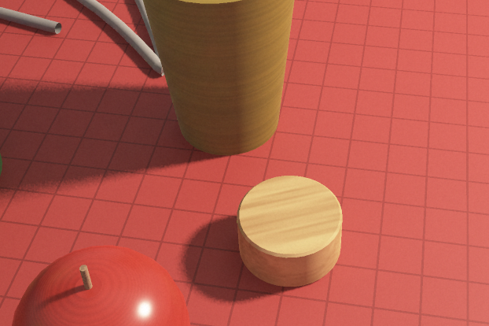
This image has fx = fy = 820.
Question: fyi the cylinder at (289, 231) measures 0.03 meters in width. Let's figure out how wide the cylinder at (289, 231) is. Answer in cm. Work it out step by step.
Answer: True span = 3.0 cm, as given
Answer: 3.0 cm
